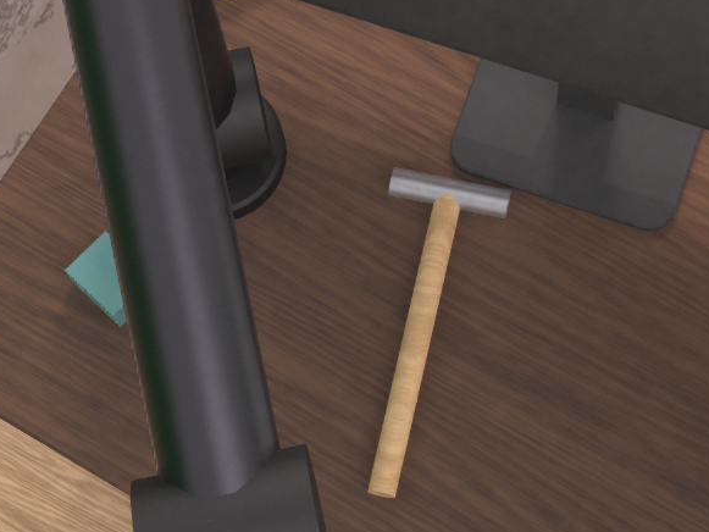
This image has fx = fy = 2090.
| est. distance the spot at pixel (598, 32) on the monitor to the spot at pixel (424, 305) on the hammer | 1 ft. |
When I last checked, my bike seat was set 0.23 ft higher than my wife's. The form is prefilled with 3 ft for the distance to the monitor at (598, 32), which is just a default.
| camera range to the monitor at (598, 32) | 6 ft. |
